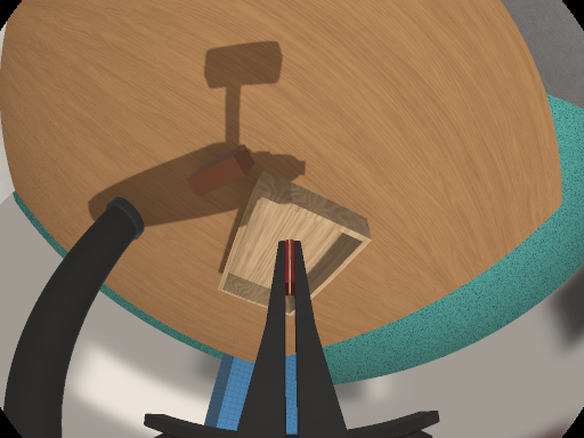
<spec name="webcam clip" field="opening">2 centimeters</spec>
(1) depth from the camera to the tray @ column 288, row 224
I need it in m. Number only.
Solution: 0.285
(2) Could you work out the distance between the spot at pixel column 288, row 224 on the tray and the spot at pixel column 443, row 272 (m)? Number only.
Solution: 0.292
